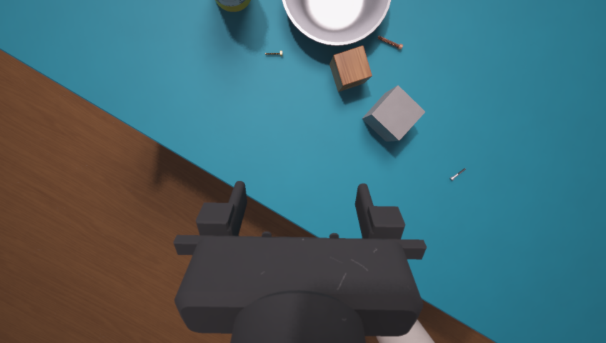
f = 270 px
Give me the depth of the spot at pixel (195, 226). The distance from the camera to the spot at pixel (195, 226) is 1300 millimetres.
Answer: 1300 millimetres
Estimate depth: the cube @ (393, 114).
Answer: About 350 millimetres
